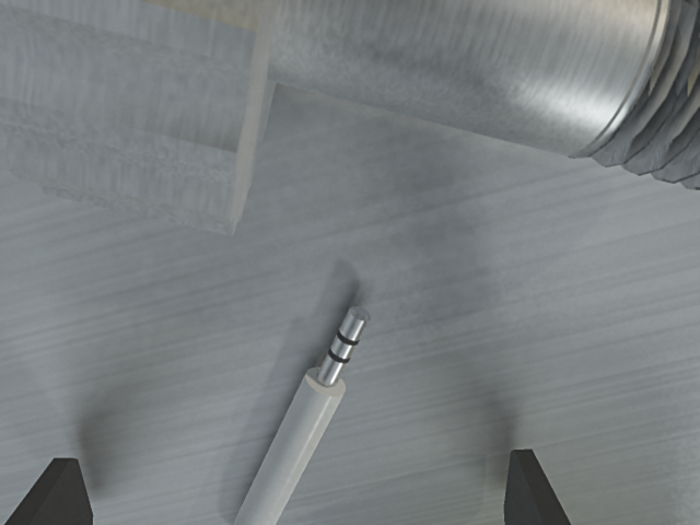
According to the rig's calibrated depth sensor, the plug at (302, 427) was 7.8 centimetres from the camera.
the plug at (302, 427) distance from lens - 7.8 centimetres
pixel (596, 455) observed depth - 8.8 centimetres
